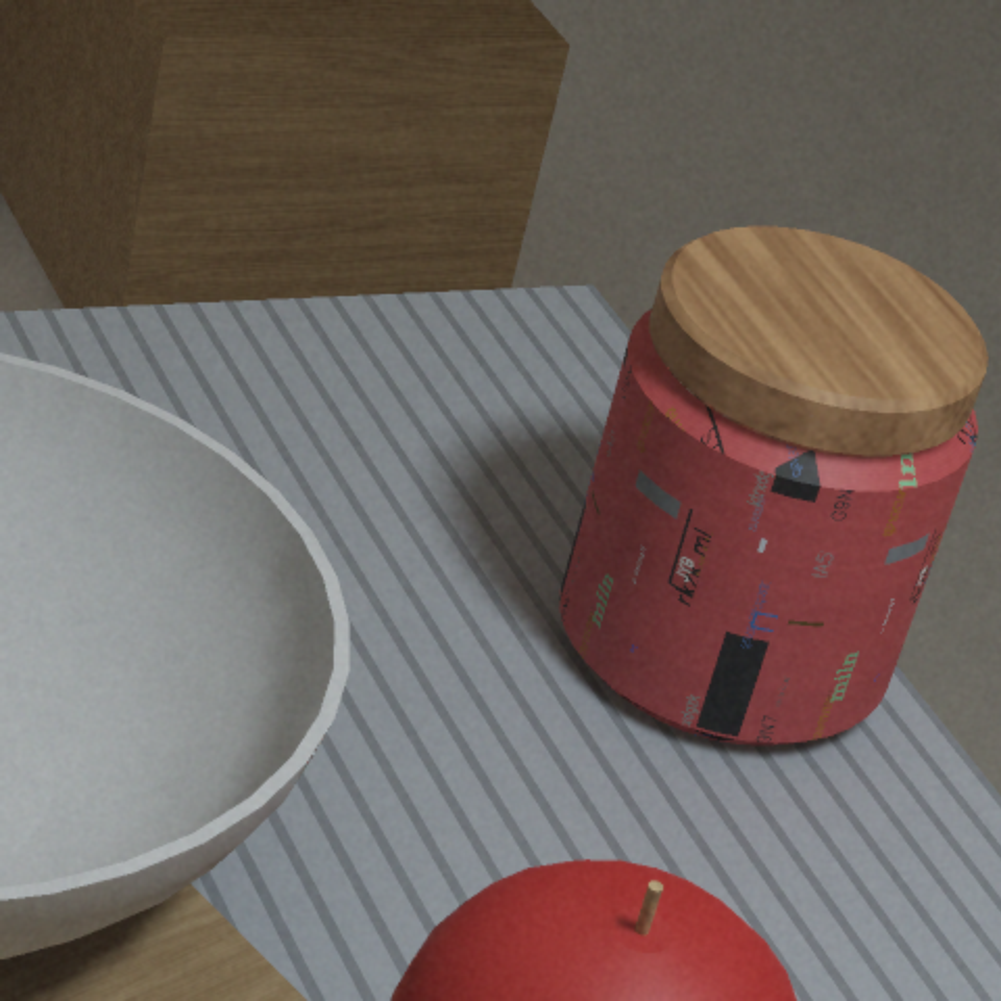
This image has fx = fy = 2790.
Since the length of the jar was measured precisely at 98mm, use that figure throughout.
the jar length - 98mm
